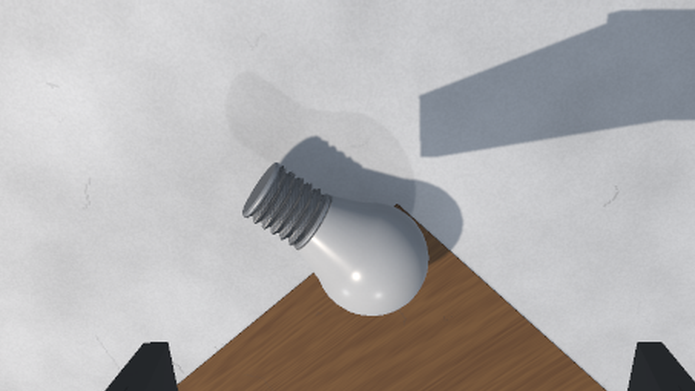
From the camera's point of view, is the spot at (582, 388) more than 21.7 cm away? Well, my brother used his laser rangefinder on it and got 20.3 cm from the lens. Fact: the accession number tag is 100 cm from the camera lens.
No
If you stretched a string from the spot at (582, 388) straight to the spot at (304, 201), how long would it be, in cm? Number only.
11
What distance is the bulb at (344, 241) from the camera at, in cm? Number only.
15.5
